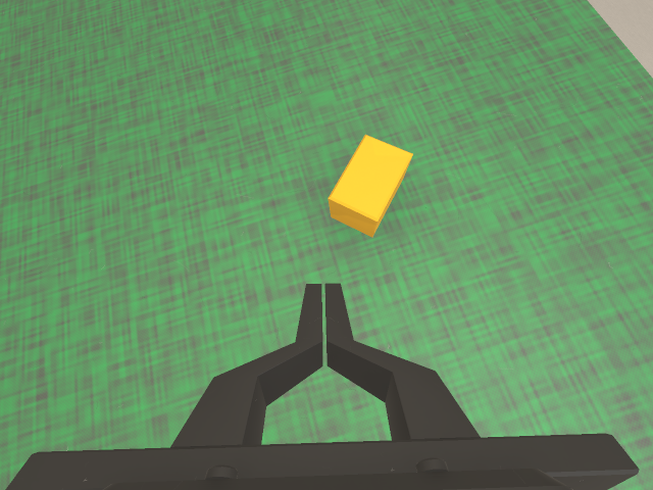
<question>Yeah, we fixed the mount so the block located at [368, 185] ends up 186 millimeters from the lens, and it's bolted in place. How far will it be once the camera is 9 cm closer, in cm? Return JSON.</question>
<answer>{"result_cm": 9.6}</answer>
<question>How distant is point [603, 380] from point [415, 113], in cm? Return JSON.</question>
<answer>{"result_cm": 24.8}</answer>
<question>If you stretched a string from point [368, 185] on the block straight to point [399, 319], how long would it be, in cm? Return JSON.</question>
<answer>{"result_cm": 10.2}</answer>
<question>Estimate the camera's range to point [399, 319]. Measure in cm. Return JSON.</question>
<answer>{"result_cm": 19.9}</answer>
